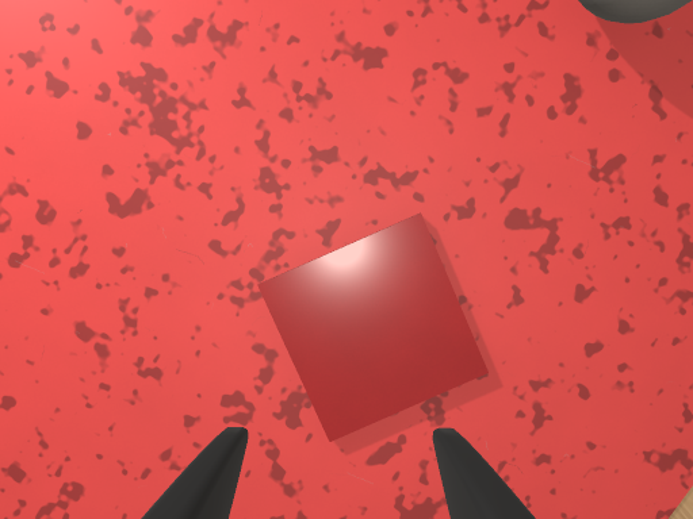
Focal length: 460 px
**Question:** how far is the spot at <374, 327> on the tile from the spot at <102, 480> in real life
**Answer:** Straight line: 13.2 cm.

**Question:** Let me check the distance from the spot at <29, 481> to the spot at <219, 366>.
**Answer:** About 9.4 cm, straight-line.

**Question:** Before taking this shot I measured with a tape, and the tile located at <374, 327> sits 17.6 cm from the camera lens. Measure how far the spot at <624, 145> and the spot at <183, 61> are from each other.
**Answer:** It comes to 17.2 cm.

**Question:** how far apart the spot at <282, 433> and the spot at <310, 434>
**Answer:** 1.1 cm

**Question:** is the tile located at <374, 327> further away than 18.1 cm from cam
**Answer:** nope

